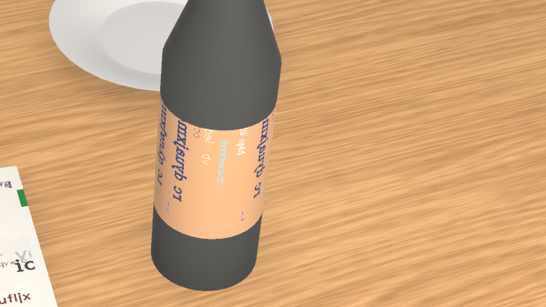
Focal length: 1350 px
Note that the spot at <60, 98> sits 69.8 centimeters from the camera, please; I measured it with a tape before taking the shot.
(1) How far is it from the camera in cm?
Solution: 69.8cm
